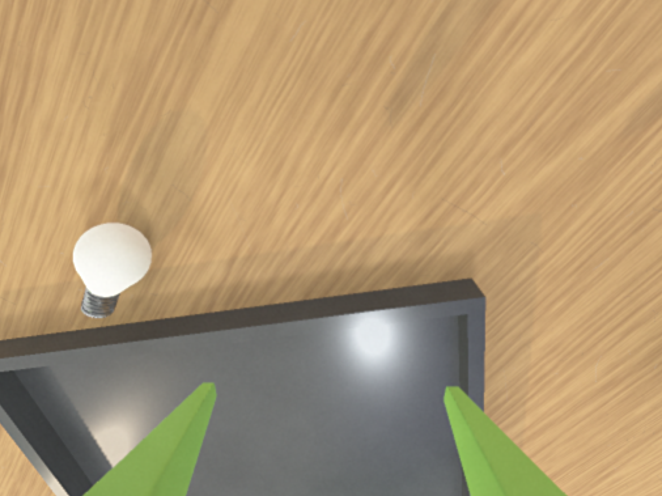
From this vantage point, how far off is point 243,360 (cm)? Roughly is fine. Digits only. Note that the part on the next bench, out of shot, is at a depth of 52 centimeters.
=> 19
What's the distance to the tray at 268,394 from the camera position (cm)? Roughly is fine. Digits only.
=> 20
